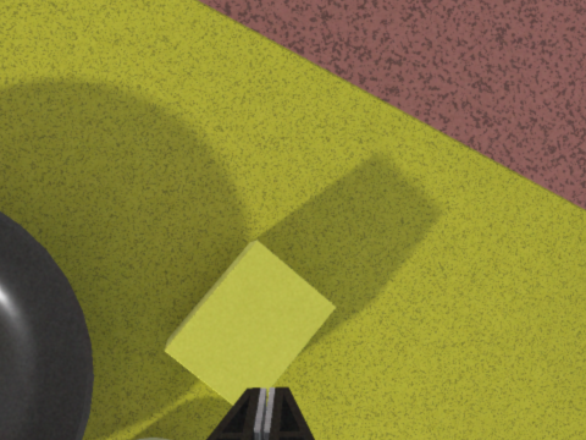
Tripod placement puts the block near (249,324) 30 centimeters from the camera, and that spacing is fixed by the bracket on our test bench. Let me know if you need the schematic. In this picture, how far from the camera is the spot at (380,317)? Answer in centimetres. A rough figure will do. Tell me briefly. That's 36 centimeters.
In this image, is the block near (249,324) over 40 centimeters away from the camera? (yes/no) no
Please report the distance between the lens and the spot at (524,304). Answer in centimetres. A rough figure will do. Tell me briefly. That's 37 centimeters.
